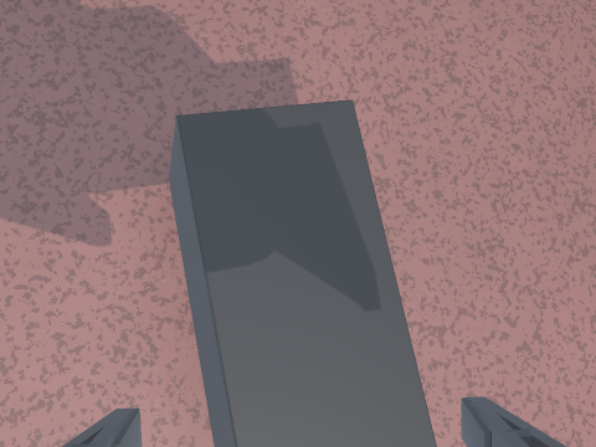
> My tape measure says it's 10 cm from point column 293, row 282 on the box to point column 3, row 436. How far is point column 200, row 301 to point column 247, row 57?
10.4 cm.
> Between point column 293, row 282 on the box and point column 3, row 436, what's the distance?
10 cm.
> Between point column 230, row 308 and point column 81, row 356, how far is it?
6.7 cm.
